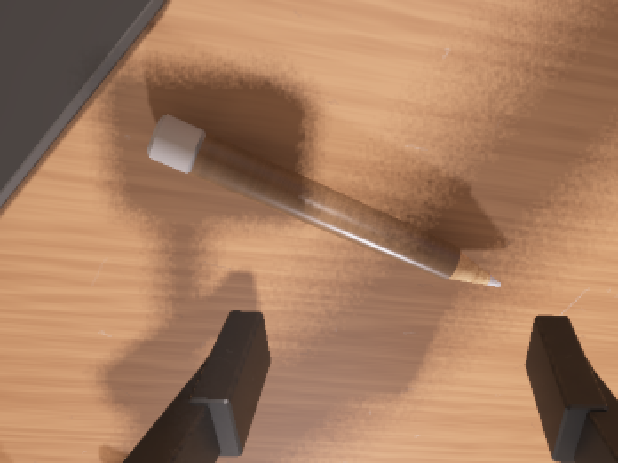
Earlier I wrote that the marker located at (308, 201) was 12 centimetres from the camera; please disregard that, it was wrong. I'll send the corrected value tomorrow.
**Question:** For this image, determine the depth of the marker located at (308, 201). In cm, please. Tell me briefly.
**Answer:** That's 14 centimetres.

